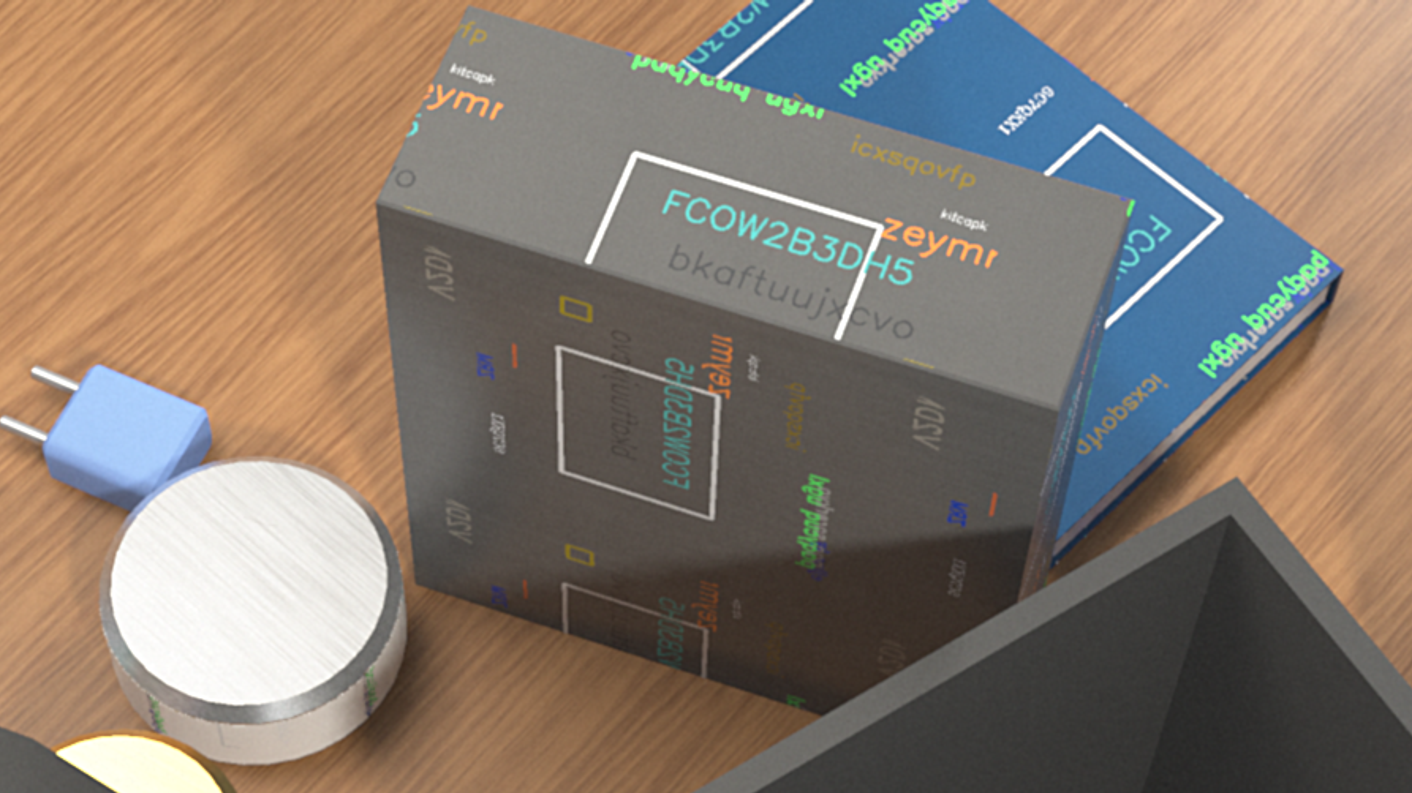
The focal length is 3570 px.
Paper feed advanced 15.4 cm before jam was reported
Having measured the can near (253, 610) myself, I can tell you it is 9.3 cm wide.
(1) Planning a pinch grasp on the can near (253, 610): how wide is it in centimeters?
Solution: 9.3 cm.
